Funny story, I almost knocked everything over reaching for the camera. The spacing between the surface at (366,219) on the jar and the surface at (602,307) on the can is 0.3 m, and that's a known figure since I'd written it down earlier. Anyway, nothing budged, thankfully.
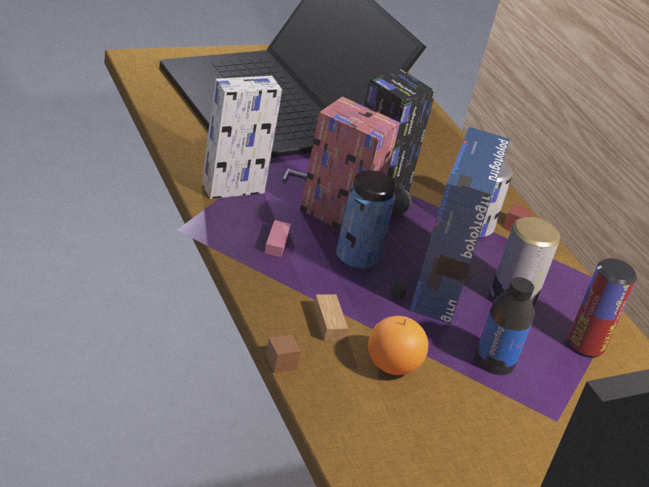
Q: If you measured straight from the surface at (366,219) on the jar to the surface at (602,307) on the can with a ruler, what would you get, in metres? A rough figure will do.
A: From what you told me, 0.3 m.
